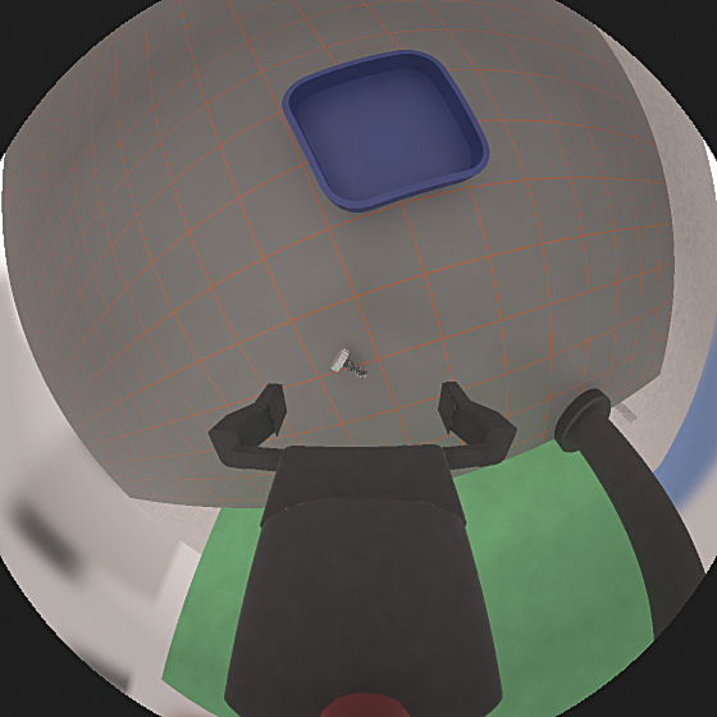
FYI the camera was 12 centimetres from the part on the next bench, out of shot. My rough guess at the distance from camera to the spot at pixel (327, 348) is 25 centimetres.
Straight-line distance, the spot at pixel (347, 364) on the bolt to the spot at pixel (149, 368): 23 centimetres.
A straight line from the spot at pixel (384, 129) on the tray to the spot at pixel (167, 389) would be 32 centimetres long.
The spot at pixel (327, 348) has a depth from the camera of 20 centimetres.
